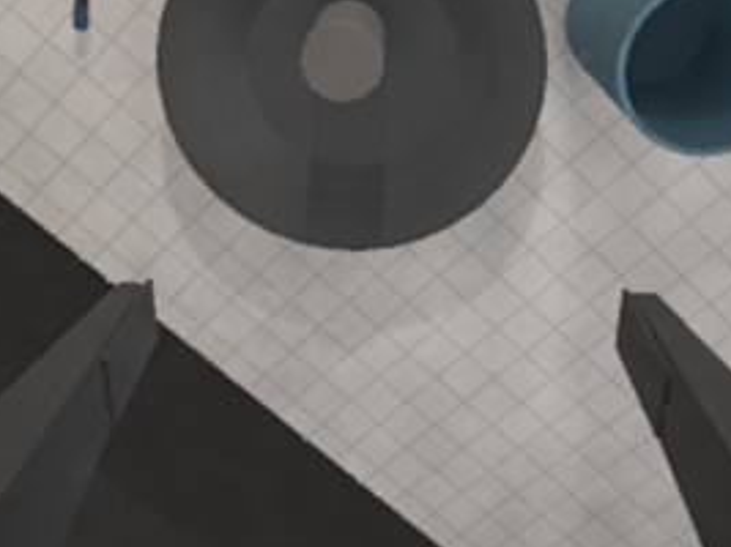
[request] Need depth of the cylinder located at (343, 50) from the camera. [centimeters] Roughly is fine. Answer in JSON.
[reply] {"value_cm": 34}
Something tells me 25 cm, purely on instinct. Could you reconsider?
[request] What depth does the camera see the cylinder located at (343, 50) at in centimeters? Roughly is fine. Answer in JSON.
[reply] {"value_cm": 34}
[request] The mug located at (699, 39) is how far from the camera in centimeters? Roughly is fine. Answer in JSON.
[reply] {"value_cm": 39}
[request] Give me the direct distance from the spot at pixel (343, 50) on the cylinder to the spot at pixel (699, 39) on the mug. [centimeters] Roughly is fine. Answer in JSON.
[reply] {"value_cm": 19}
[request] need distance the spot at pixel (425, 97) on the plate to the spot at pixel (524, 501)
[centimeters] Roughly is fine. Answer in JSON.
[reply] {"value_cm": 29}
